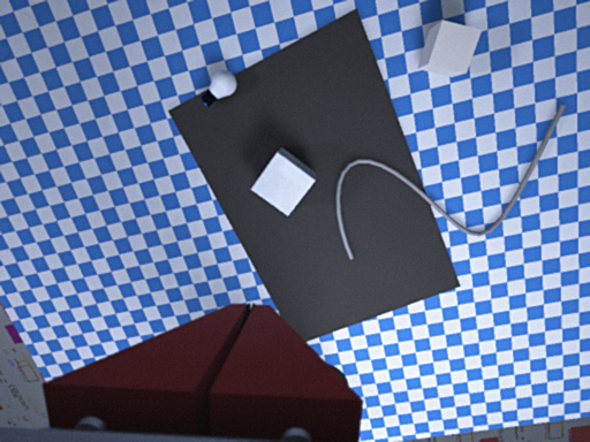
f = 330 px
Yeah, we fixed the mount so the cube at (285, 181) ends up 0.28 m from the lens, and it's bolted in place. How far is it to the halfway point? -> 0.14 m.
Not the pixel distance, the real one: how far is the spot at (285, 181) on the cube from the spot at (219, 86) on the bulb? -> 0.096 m.
